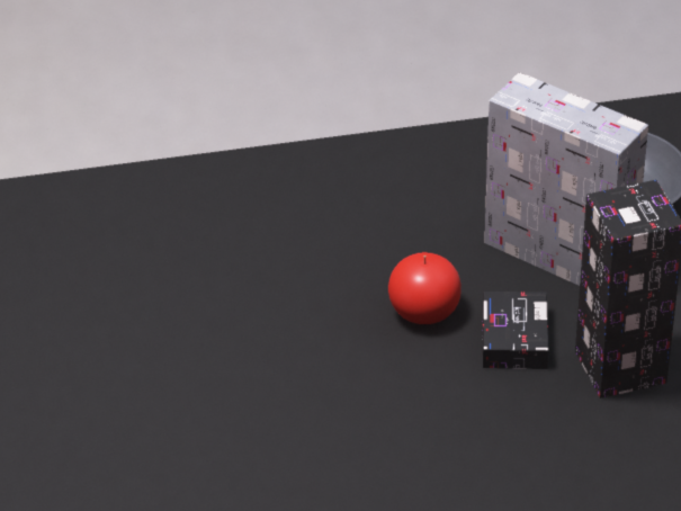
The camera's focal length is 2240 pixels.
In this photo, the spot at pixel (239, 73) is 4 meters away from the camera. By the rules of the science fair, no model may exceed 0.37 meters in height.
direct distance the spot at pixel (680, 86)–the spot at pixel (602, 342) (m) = 1.9
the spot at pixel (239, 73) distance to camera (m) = 4
